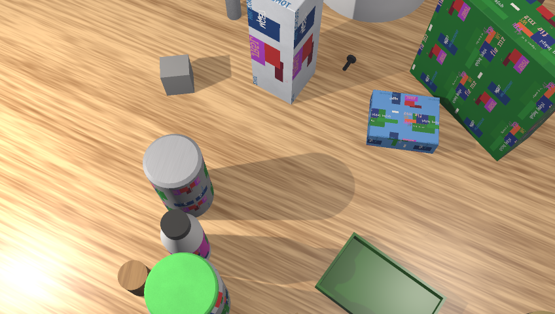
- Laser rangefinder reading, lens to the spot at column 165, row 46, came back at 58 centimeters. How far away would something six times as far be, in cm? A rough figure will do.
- 348 centimeters
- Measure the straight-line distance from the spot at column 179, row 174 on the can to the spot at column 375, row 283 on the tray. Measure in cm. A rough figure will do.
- 21 centimeters
